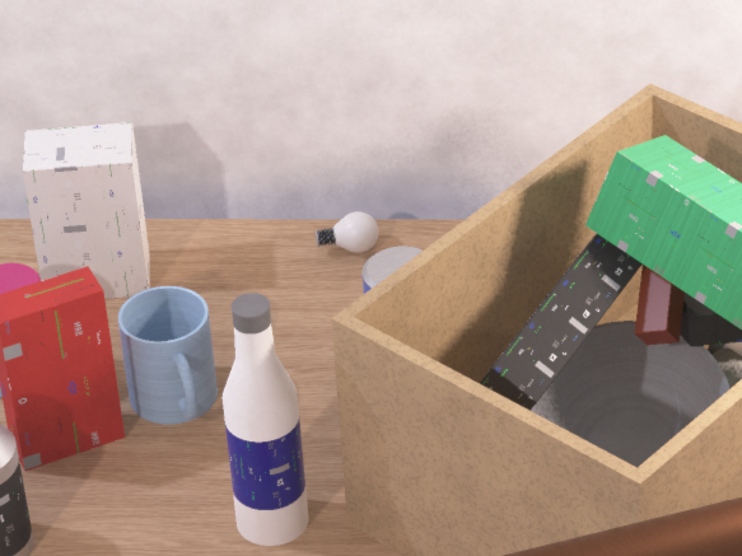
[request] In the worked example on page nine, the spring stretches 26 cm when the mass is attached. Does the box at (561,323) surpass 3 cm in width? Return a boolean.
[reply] True
